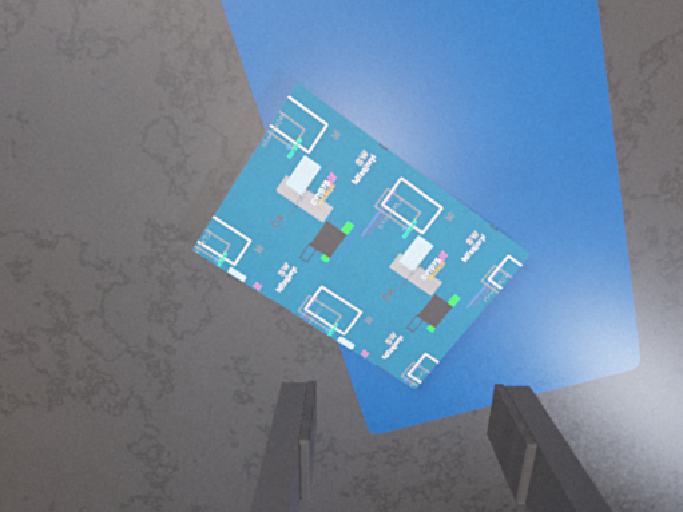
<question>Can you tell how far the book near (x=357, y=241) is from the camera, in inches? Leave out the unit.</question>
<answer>11.3</answer>
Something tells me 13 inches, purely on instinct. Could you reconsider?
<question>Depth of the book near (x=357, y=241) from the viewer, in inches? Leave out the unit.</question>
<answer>11.3</answer>
